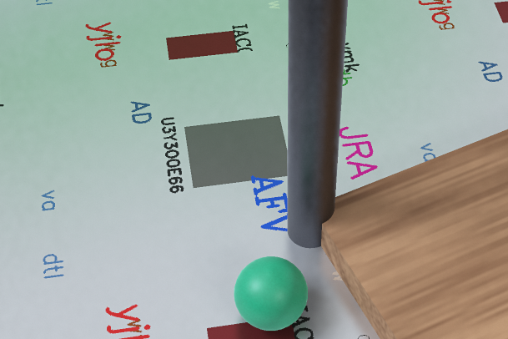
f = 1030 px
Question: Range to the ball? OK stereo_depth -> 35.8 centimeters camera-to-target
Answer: 35.8 centimeters.

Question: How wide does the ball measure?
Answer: About 2.6 centimeters.

